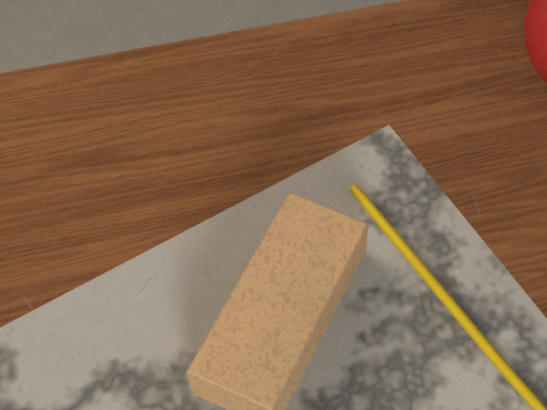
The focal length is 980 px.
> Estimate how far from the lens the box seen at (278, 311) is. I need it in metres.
0.457 meters.
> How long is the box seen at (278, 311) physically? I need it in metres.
0.108 meters.
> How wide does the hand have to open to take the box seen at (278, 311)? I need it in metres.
0.048 meters.
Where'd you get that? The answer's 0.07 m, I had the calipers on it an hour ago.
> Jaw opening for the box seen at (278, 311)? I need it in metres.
0.07 meters.
